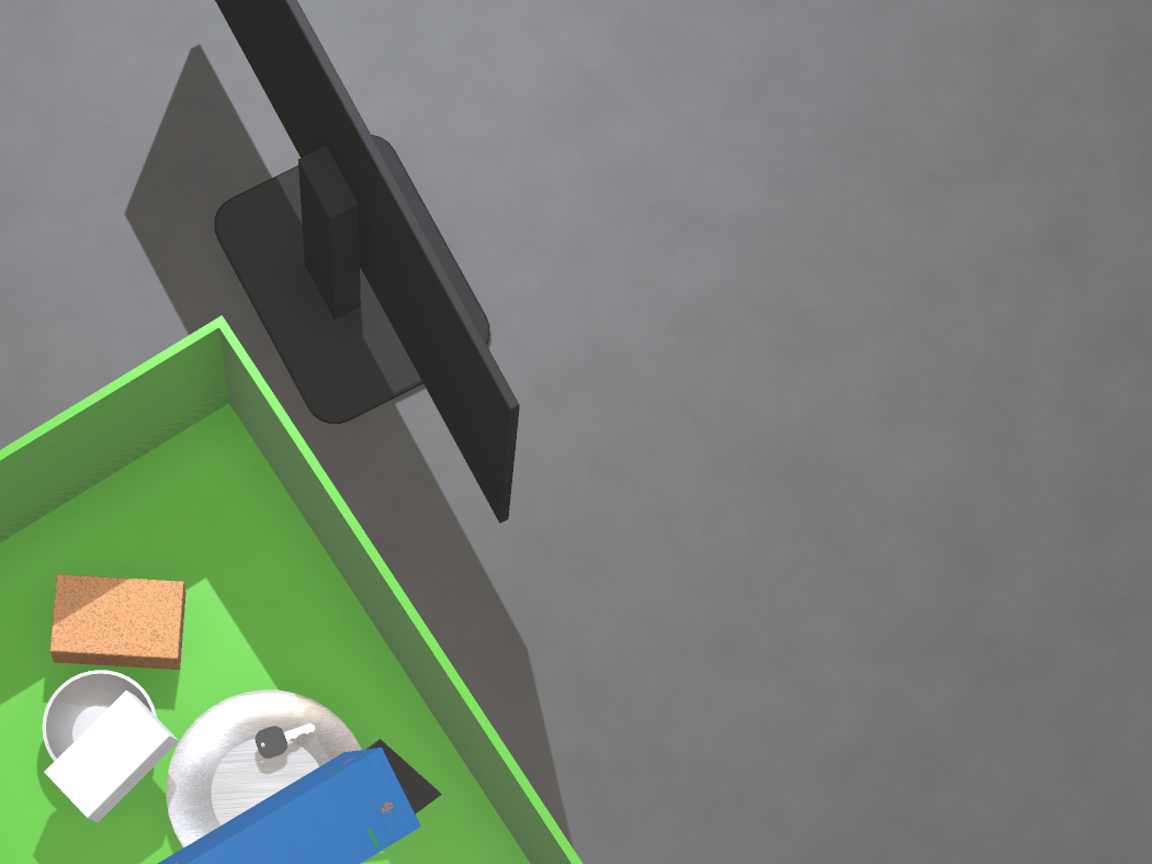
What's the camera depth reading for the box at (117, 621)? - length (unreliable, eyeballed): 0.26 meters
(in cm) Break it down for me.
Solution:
Physical size: about 10.6 cm
Endpoints: (53, 618), (182, 625)
Size in pixels = sqrt((182 - 53)^2 + (625 - 618)^2) = 129 px
Focal length: about 4400 px
Distance = focal length * physical size / size in pixels = 4400 * 10.6 / 129 = 361.6 cm
